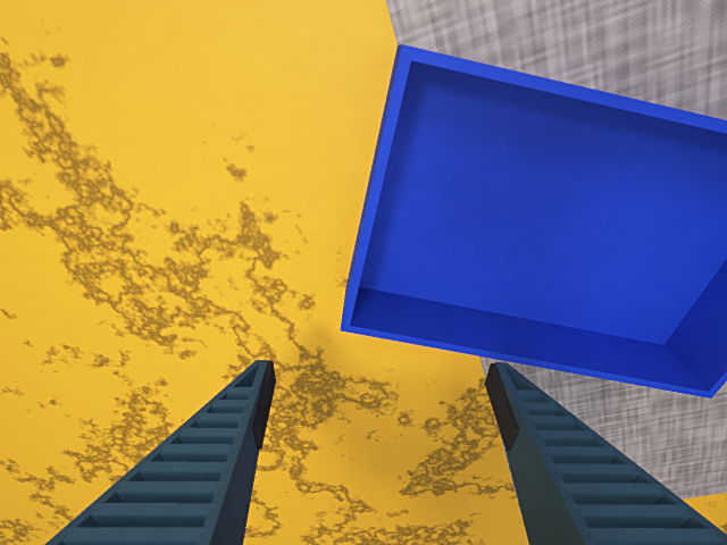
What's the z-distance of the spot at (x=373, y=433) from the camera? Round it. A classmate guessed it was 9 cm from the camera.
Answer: Around 23 cm.
